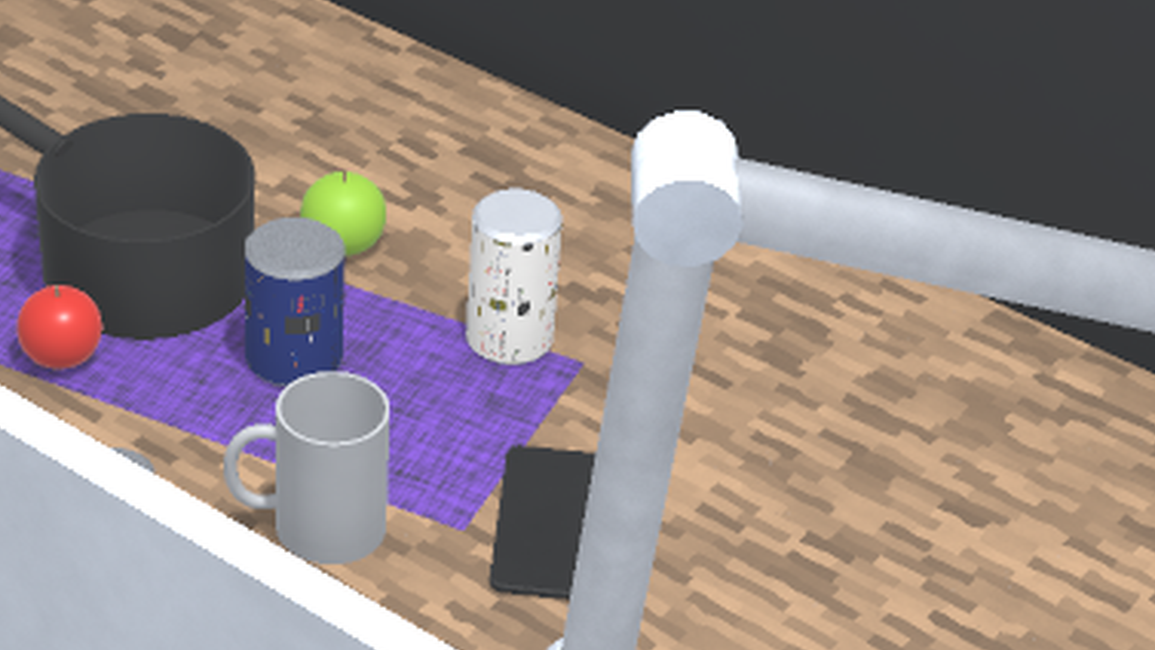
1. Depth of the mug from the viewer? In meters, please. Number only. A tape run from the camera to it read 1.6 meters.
1.6
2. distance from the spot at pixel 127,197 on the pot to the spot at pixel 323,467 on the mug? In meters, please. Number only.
0.36
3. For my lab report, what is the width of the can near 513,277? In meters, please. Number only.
0.05
